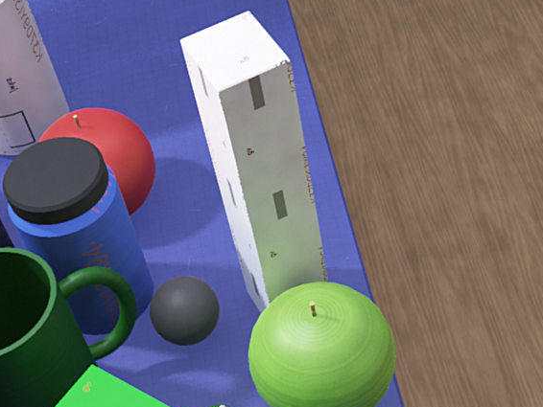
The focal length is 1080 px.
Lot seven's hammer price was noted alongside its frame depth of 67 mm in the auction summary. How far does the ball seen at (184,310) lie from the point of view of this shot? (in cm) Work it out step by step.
Physical size ≈ 4.1 cm
Opposite edges: (150, 310), (219, 310)
Size in pixels = 219 − 150 = 69 px
Depth = focal length × physical size ÷ size in pixels = 1080 × 4.1 ÷ 69 = 64.2 cm
